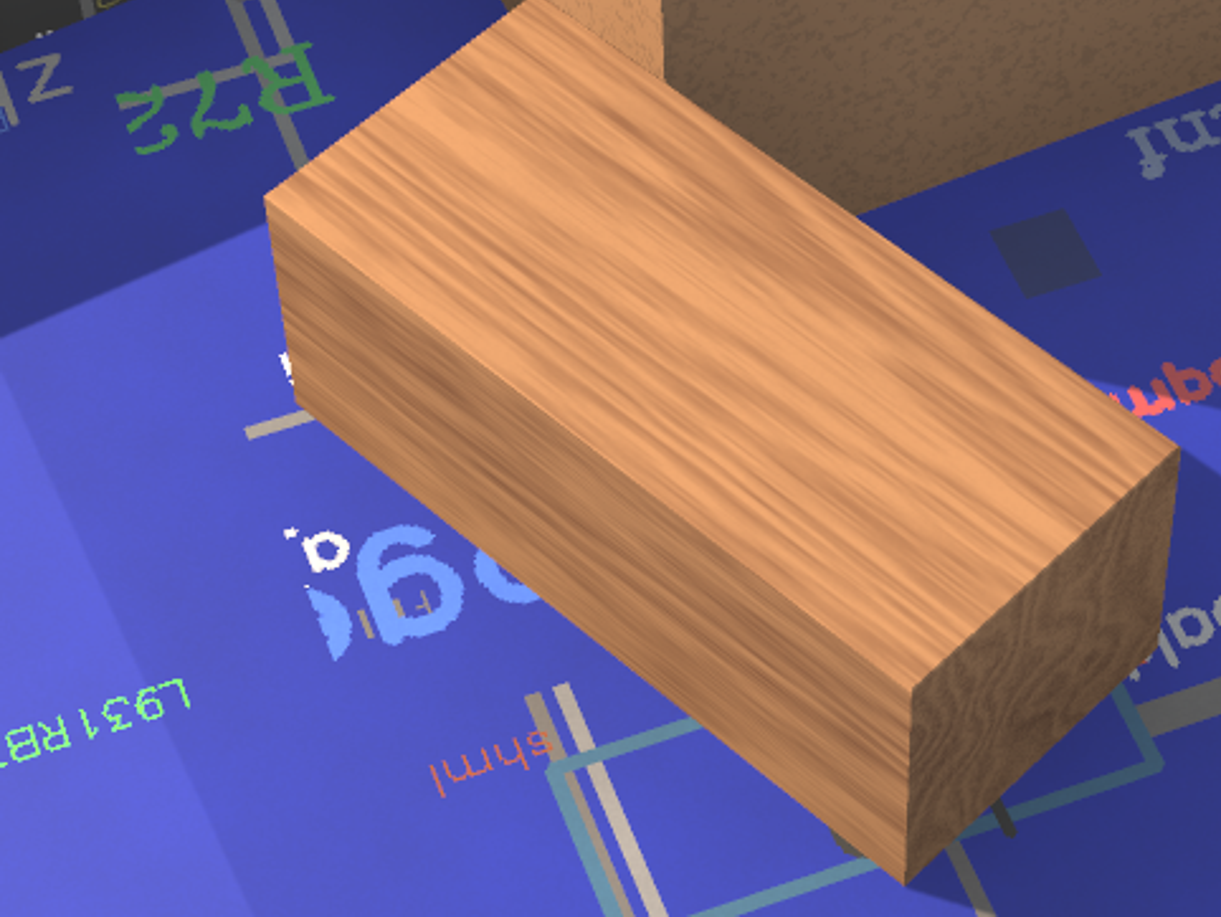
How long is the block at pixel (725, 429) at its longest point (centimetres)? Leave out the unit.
14
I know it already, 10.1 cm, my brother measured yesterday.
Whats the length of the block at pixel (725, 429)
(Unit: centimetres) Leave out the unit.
10.1
